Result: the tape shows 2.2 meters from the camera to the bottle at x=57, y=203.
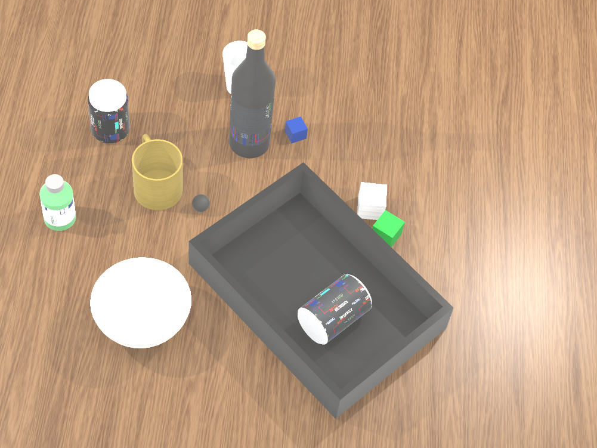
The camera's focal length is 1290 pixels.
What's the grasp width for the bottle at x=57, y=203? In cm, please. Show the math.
Depth = 220.0 cm (your figure)
Edges: (41, 205), (73, 199)
Size in the image = √((73 − 41)² + (205 − 199)²) = 33 px
Actual size = depth × size in the image ÷ focal length = 220.0 × 33 ÷ 1290 = 5.6 cm
